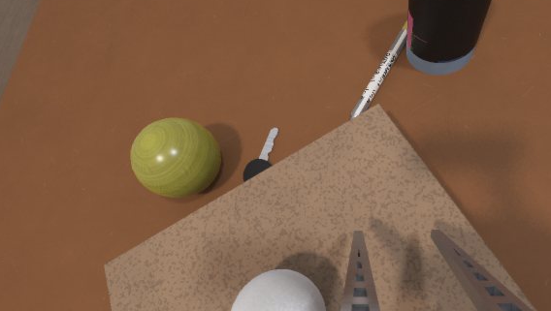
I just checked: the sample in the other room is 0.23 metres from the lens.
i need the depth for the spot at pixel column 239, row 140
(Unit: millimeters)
Approximately 278 millimetres.
